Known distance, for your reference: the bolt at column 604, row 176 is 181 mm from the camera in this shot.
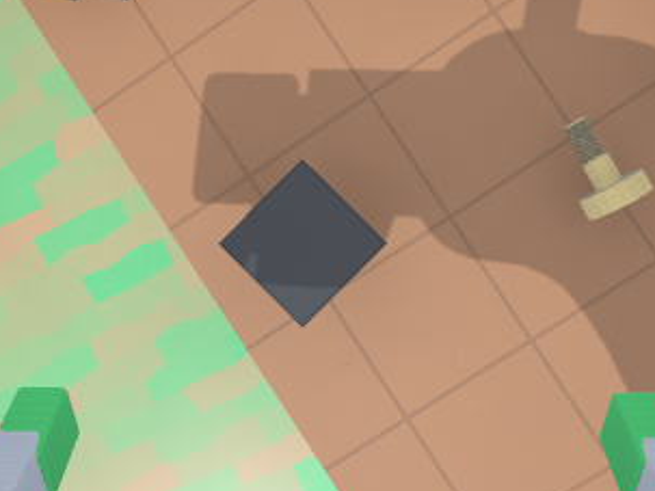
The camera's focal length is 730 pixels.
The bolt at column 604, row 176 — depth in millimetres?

181 mm

